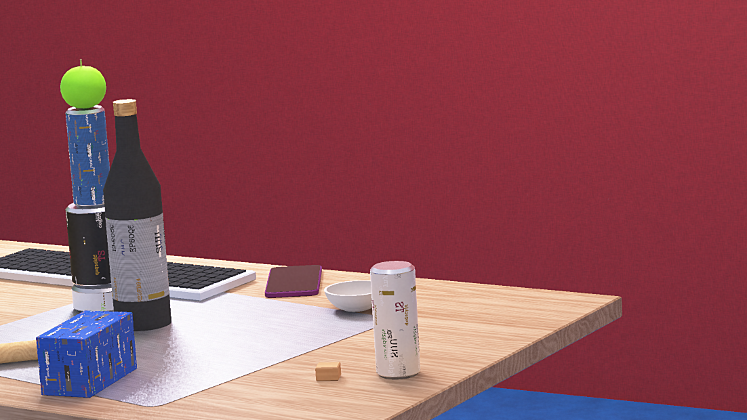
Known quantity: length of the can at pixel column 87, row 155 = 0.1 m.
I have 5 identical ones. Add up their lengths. That would be 0.5 m.
